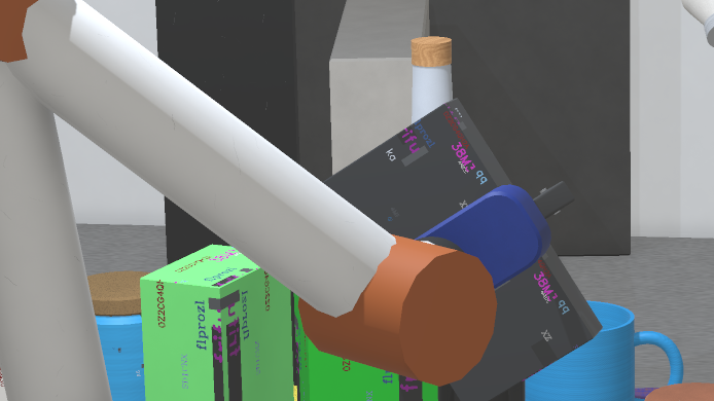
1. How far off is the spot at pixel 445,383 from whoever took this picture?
Approx. 1.5 m
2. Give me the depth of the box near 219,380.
Approx. 1.89 m
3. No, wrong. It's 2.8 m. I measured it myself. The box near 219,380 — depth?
2.8 m
